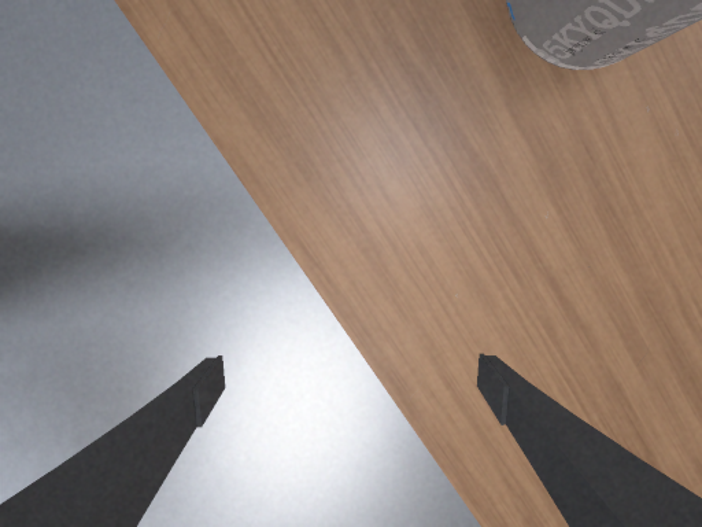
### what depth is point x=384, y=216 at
Approx. 18.1 centimetres

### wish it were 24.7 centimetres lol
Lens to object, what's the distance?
Approx. 18.1 centimetres

